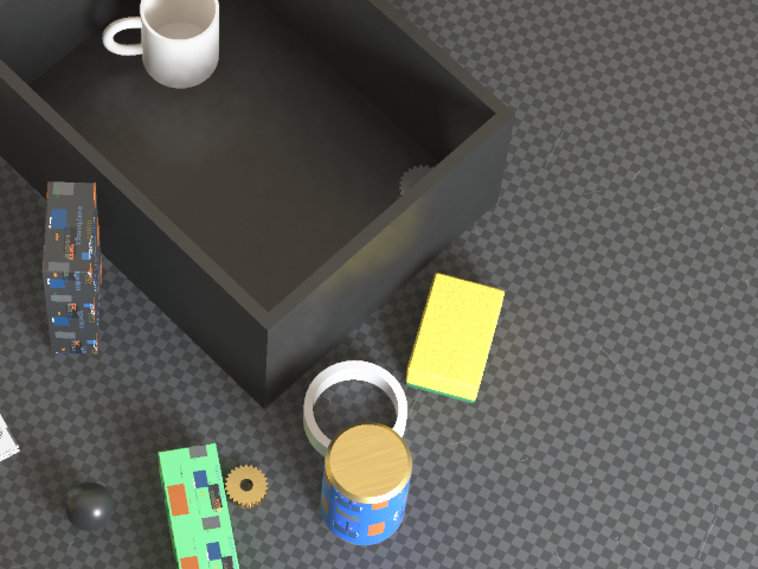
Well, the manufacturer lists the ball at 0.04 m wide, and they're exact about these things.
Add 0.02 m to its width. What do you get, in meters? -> 0.06 m
